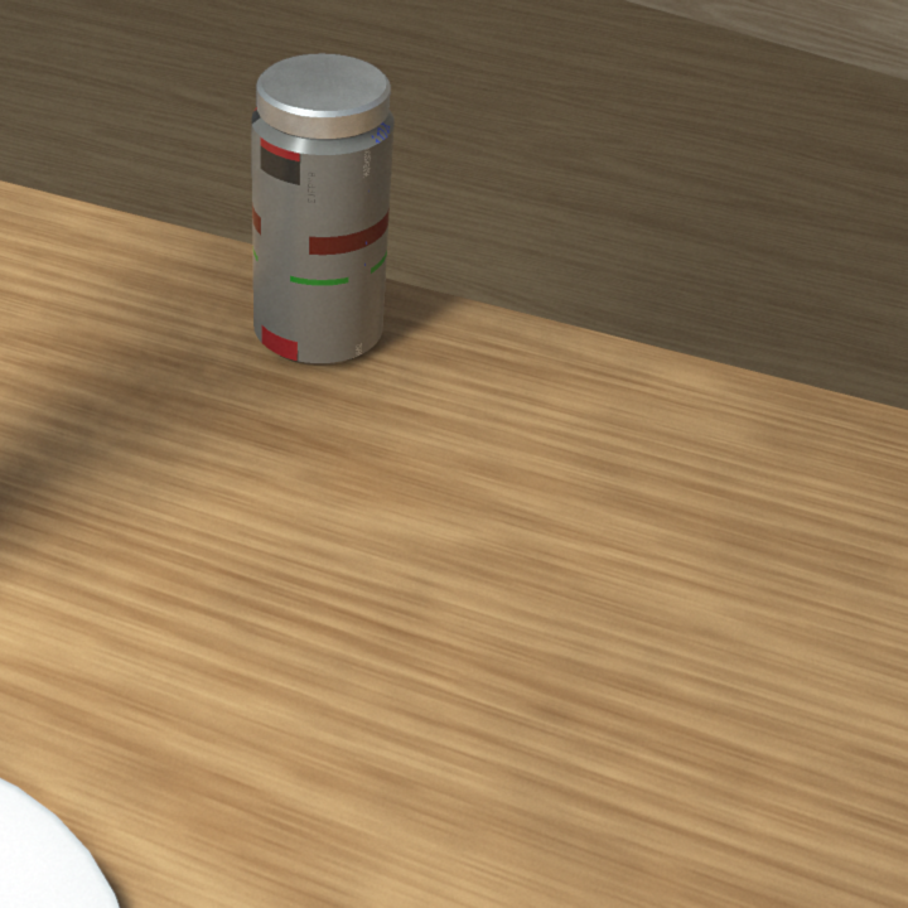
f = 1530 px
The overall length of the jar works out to 6.1 in.
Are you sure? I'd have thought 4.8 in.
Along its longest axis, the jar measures 6.1 in.
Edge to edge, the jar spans 2.6 in.
